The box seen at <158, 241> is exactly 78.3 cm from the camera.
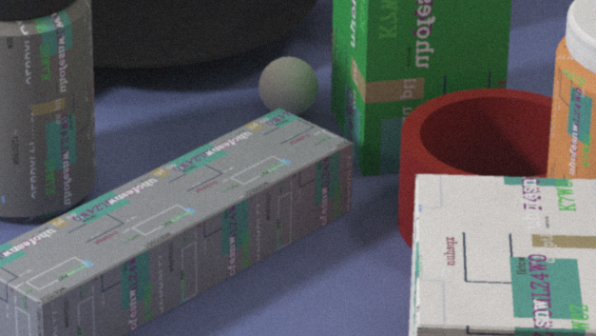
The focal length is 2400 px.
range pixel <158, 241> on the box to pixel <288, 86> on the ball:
13.7 cm
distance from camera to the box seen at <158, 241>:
78.3 cm
